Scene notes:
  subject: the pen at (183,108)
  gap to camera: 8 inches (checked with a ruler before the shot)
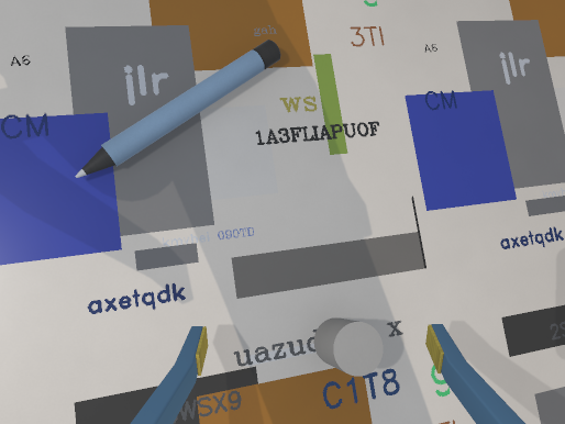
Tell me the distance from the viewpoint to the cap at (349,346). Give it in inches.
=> 7.3 inches
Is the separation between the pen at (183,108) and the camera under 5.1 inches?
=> no
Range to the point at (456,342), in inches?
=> 8.9 inches
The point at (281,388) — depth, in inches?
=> 8 inches
